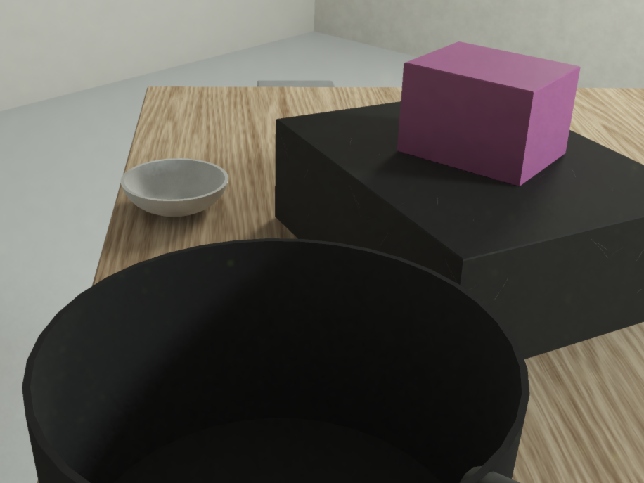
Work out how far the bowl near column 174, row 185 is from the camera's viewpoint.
756 millimetres.

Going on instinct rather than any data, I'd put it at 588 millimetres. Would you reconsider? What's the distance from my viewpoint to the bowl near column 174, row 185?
756 millimetres.

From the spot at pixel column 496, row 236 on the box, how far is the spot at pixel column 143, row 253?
282 millimetres.

